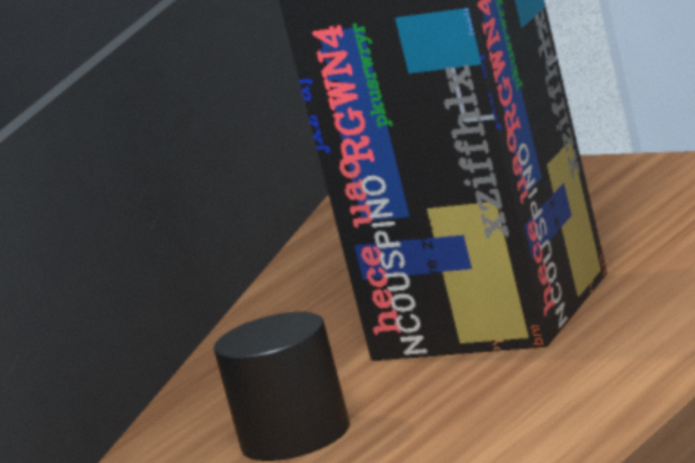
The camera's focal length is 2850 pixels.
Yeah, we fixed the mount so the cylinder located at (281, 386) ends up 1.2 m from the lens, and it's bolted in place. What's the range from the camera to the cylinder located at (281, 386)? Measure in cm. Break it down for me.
Distance = 120.0 cm, as given
No estimate is needed, so the answer is 120.0 cm.
